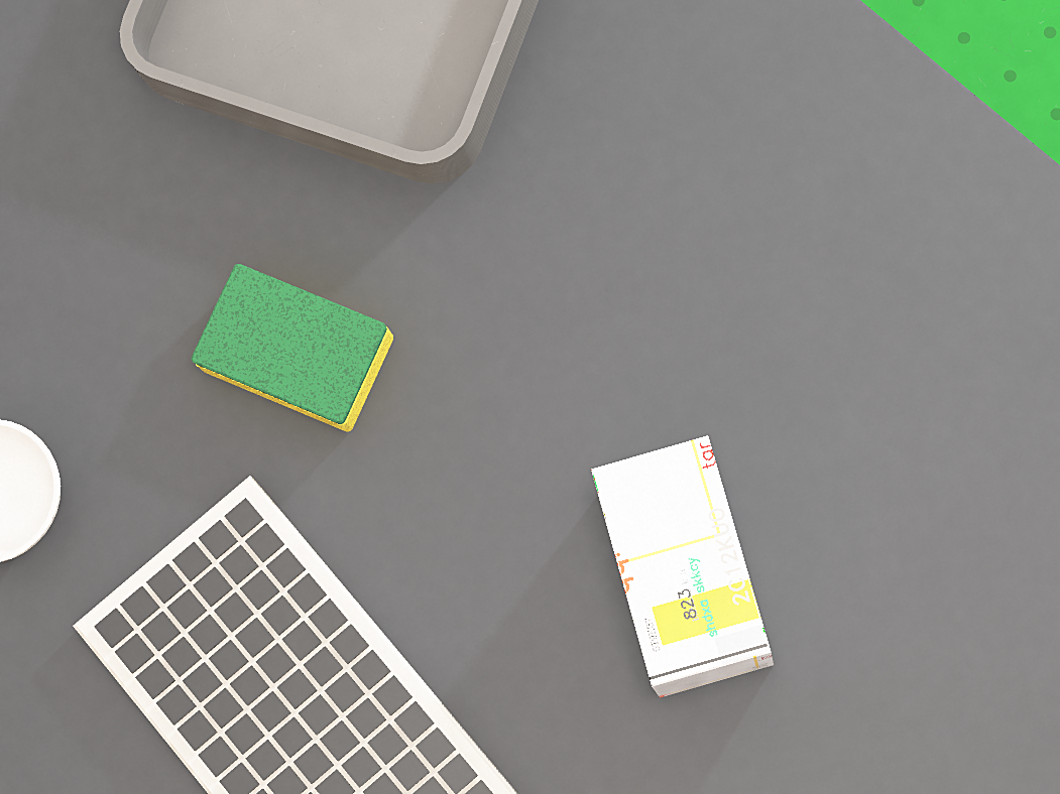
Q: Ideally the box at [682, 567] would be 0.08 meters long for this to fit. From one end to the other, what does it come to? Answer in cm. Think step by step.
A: Distance from the camera ≈ 140.3 cm
Opposite edges: (649, 452), (715, 682)
Apparent span = √((715 - 649)² + (682 - 452)²) = 239 px
Focal length ≈ 2590 px
Physical span = distance from the camera × apparent span / focal length = 140.3 × 239 / 2590 = 12.9 cm
